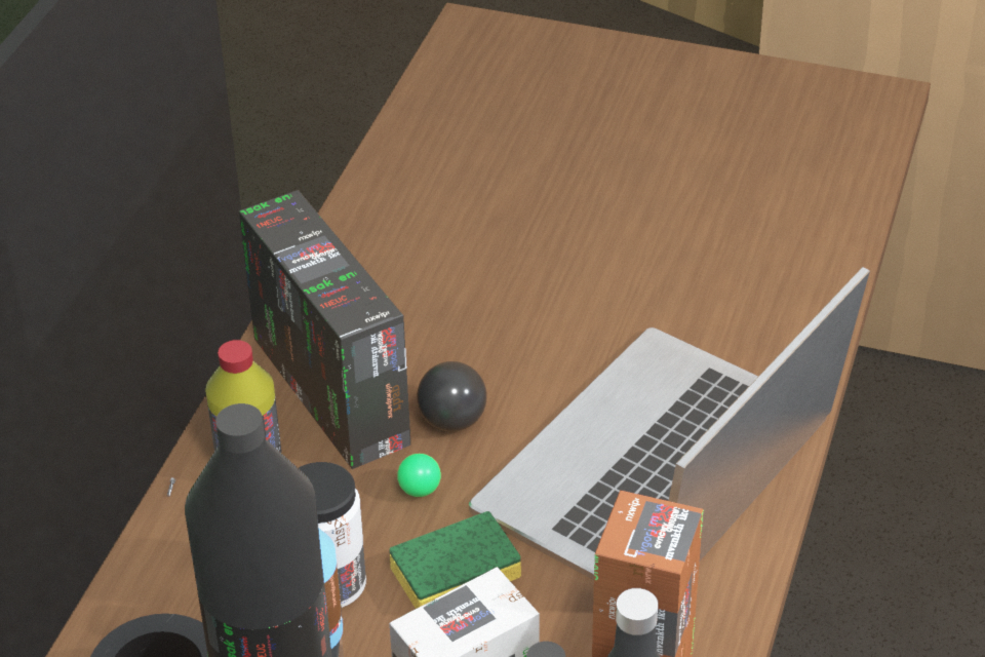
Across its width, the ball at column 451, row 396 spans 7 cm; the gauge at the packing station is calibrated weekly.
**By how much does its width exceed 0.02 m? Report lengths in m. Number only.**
0.05

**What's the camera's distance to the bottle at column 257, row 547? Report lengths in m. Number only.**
1.46

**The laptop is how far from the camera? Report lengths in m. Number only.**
2.11

